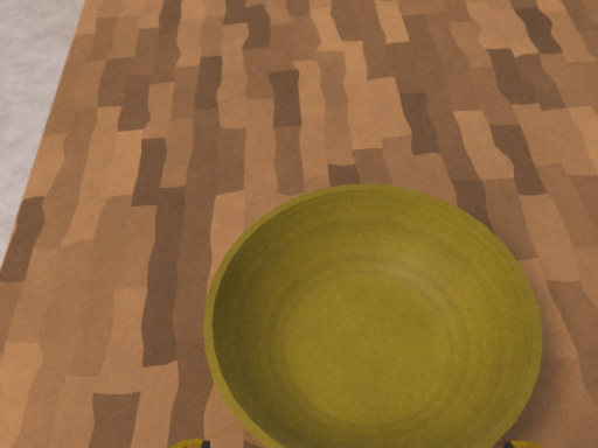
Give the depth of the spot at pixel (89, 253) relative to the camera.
250 mm

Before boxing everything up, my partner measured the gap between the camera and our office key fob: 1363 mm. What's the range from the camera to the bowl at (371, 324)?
216 mm

